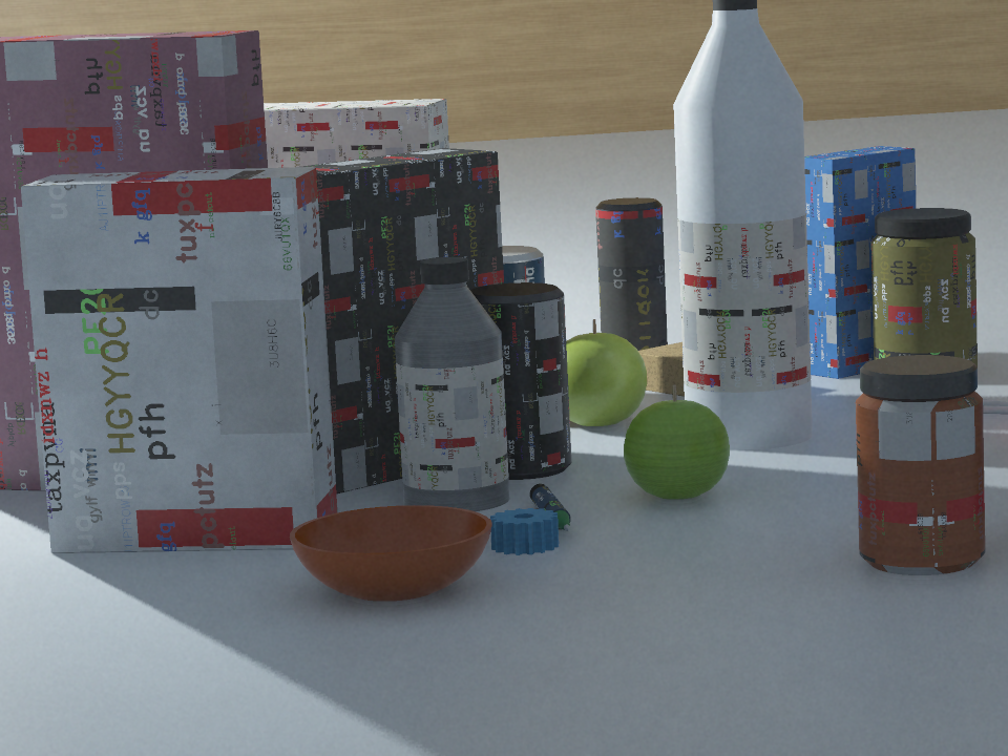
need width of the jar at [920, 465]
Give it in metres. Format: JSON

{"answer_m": 0.07}

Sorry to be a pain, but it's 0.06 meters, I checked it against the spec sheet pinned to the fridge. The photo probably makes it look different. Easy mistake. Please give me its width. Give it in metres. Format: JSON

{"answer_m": 0.06}

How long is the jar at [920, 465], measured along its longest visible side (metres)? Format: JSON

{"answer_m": 0.11}

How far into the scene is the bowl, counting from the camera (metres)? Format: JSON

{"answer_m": 1.32}

